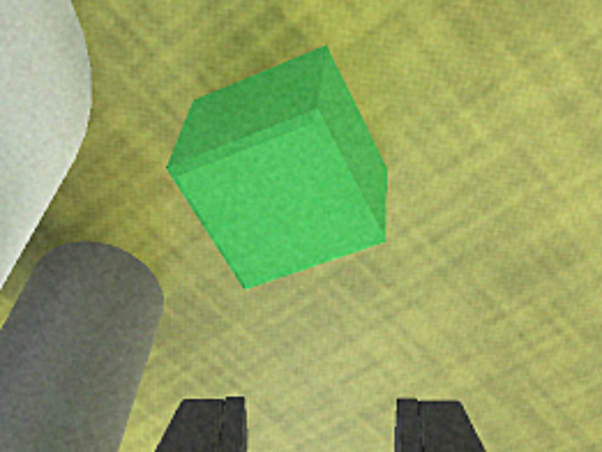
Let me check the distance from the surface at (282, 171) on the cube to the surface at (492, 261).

~2.1 inches

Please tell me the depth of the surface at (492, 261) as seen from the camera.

~6.4 inches

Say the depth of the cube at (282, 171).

~5 inches

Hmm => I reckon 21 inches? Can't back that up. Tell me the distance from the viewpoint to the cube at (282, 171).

~5 inches

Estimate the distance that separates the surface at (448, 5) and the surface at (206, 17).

~1.5 inches

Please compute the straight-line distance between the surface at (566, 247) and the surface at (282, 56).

~2.4 inches

